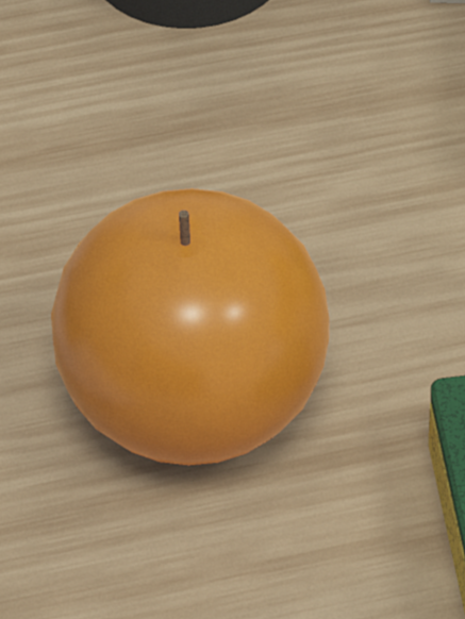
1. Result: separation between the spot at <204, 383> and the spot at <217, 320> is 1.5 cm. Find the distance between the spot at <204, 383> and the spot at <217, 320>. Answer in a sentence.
The vector from the spot at <204, 383> to the spot at <217, 320> has a length of 1.5 cm.
